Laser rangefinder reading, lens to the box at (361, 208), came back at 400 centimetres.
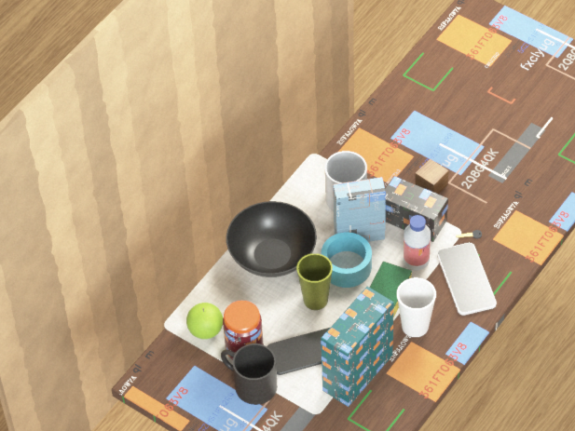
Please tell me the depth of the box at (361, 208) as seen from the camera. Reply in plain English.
I'll go with the given 400 centimetres.
